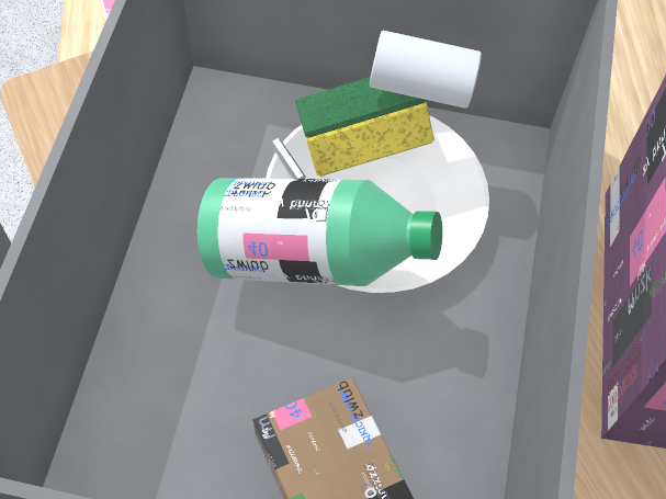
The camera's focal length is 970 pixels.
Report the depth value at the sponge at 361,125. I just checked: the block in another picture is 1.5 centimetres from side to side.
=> About 66.1 centimetres.
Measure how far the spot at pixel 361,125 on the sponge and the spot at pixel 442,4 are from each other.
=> About 10 centimetres.
